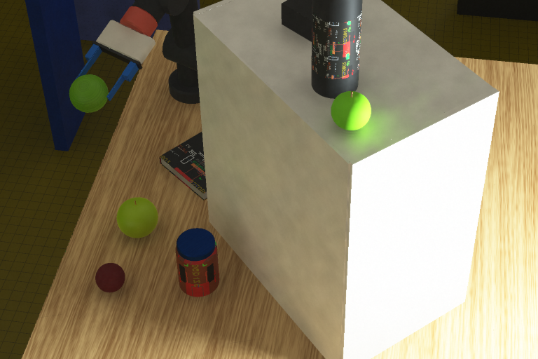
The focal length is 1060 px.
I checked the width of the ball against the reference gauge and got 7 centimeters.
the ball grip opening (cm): 7
